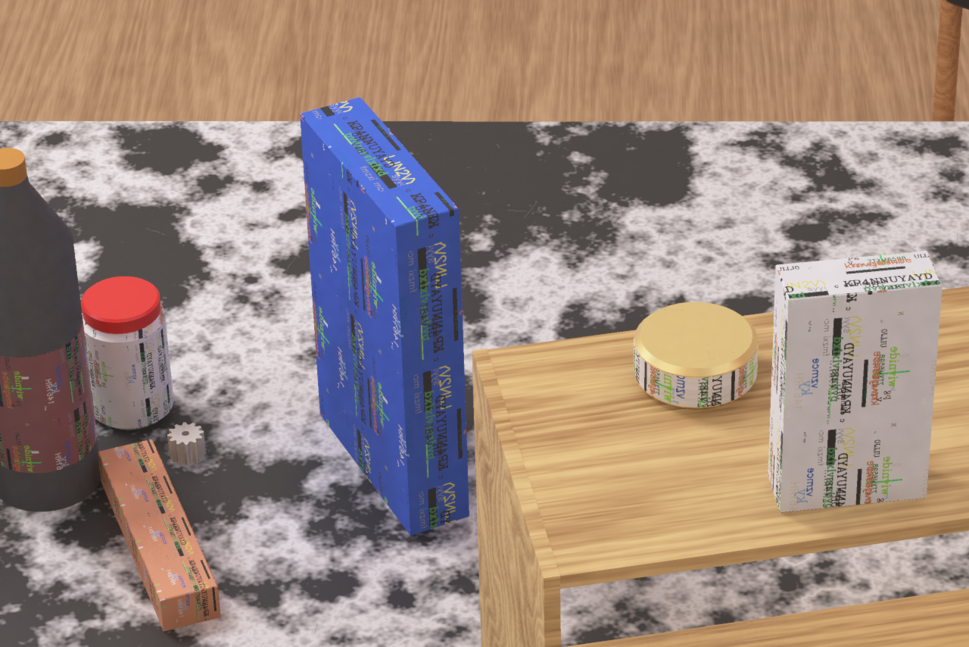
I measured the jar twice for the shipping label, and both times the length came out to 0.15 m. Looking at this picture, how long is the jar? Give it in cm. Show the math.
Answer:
Physical size = 15.0 cm (given)
Answer: 15.0 cm
